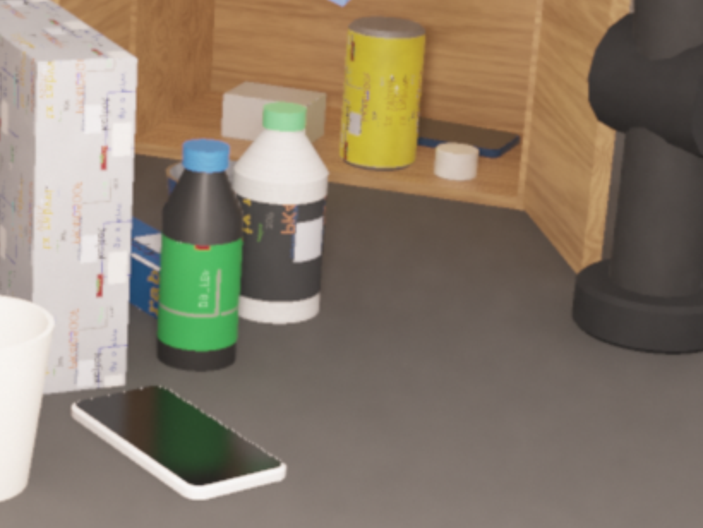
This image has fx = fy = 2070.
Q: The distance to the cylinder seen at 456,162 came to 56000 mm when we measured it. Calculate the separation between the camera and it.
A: I think there's been a mix-up: it looks like 1755 mm, not 56000 mm.
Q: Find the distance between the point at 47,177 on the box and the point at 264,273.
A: 230 mm
